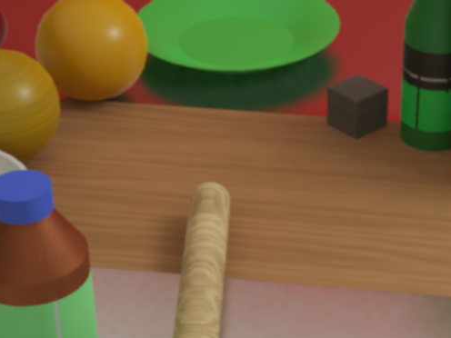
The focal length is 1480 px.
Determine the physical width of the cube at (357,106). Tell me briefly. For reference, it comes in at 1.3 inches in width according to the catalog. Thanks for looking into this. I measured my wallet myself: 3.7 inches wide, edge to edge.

In reality, the cube at (357,106) is 1.3 inches wide.

